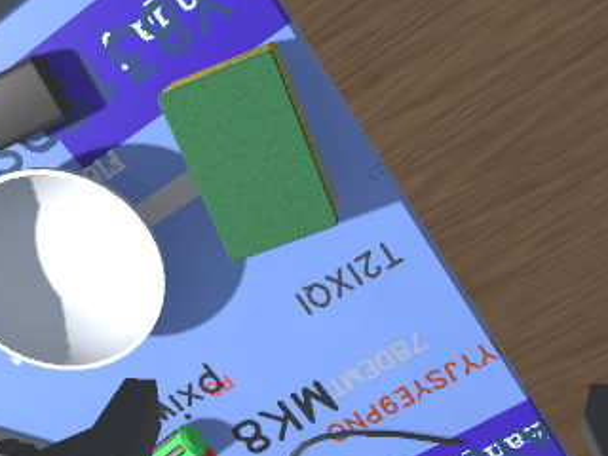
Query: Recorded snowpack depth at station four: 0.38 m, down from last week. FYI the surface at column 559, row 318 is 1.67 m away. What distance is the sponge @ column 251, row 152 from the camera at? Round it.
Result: 0.51 m
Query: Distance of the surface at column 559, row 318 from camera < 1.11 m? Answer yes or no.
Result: No
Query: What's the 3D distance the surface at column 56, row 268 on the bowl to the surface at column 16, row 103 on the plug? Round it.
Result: 0.14 m
